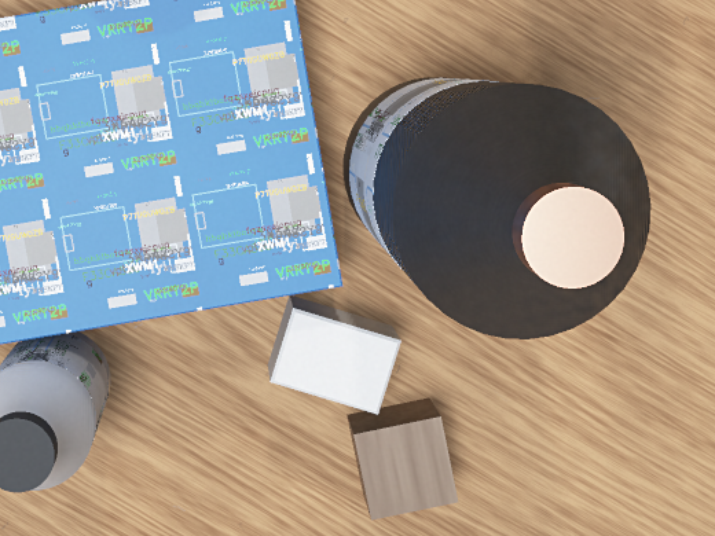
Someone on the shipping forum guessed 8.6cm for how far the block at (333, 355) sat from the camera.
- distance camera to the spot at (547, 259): 47.1cm.
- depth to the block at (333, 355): 74cm.
